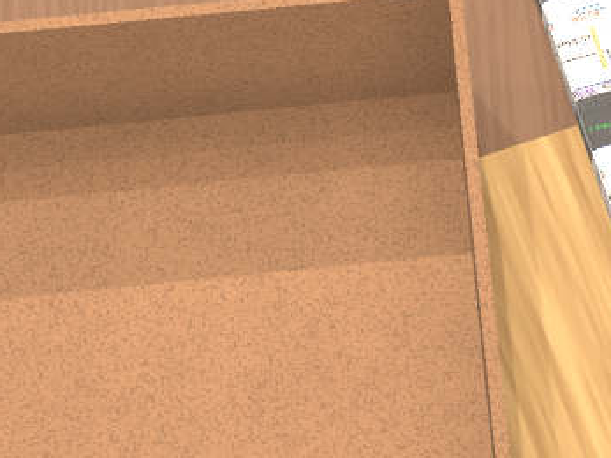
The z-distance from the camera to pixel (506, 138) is 896 mm.
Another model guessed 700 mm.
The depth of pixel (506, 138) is 896 mm.
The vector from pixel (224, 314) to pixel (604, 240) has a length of 130 mm.
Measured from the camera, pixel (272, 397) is 862 mm away.
